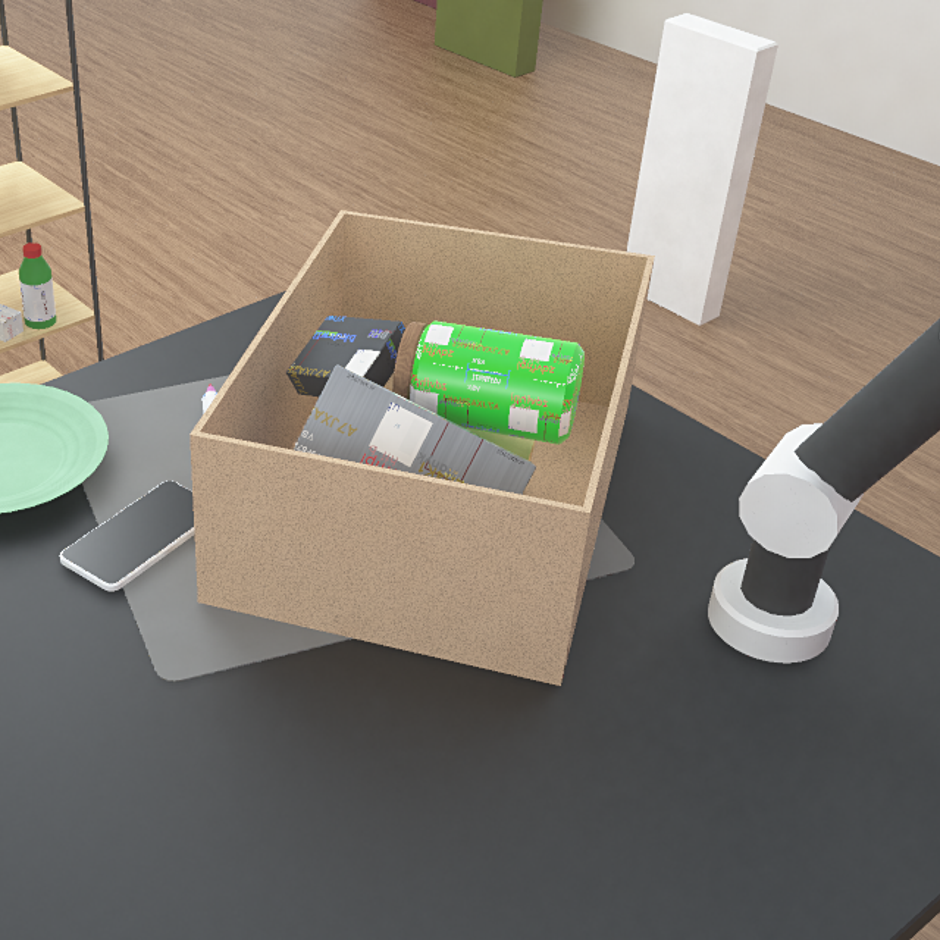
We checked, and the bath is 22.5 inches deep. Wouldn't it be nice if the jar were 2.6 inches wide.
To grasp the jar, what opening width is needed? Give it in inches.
~3.1 inches
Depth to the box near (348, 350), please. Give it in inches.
~46.1 inches
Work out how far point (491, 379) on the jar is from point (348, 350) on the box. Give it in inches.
~5.4 inches
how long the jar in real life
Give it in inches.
~5.7 inches
